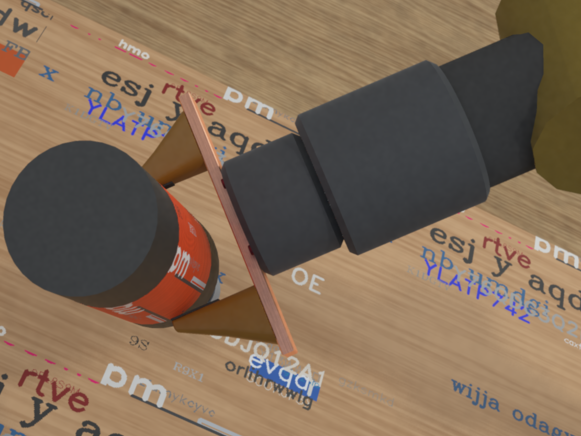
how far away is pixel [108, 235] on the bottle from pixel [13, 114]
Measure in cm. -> 50.5 cm
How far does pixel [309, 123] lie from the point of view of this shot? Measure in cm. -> 52 cm
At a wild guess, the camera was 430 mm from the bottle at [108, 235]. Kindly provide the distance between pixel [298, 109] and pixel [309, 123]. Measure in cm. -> 178.6 cm
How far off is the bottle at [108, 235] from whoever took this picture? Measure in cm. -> 42.9 cm
